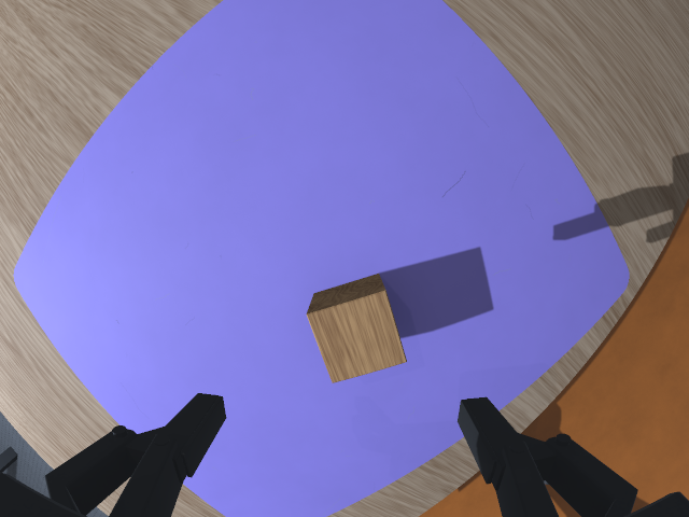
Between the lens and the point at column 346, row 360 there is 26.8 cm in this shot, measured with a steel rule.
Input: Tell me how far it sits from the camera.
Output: 26.8 cm
